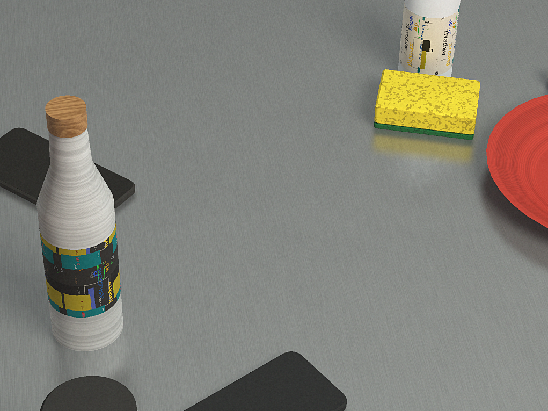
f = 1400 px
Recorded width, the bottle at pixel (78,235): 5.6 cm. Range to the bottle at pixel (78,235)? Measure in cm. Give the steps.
Physical size = 5.6 cm, as given
Edges: (39, 227), (114, 218)
Apparent size = √((114 - 39)² + (227 - 218)²) = 76 px
Distance from the camera = focal length · physical size / apparent size = 1400 · 5.6 / 76 = 103.2 cm
